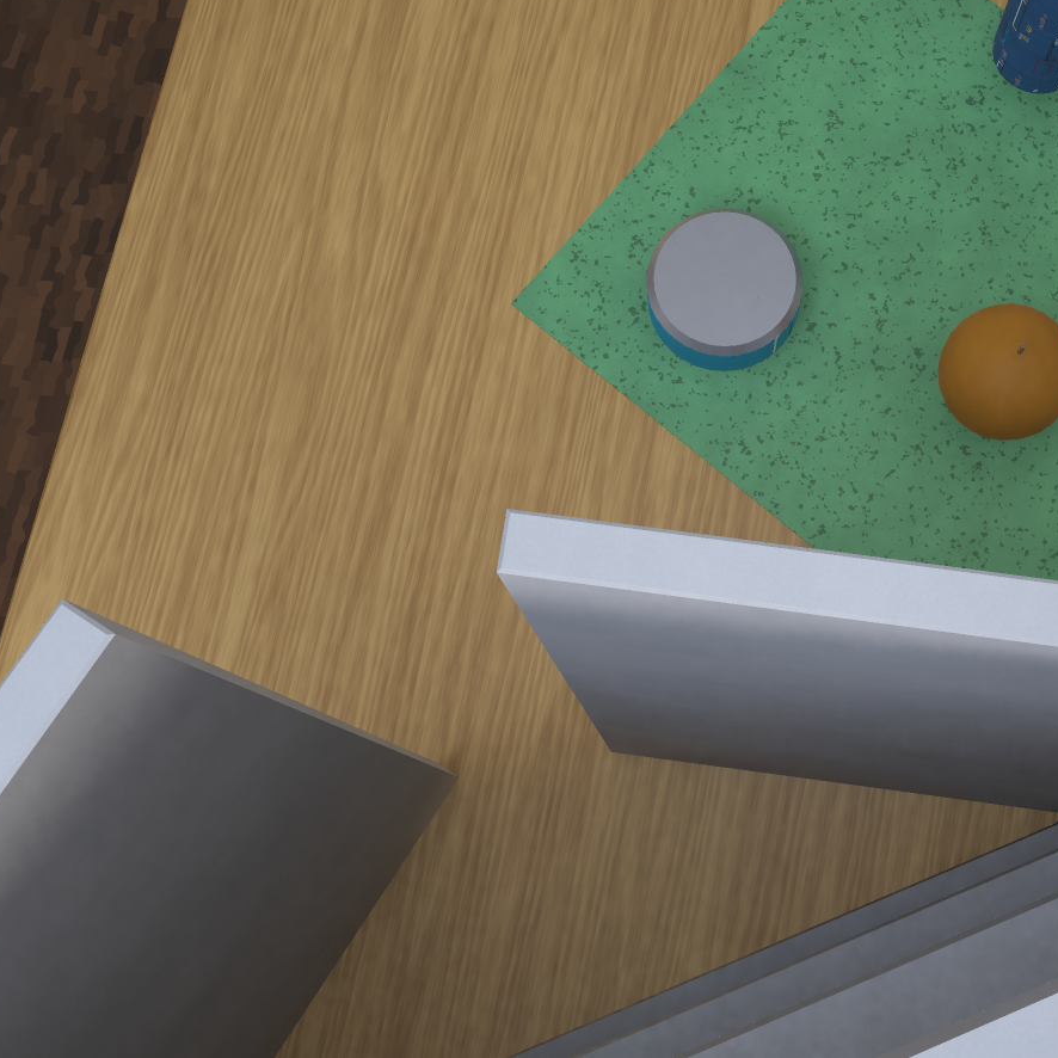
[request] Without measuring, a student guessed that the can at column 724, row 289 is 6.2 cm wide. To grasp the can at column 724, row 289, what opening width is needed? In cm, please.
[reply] 8.4
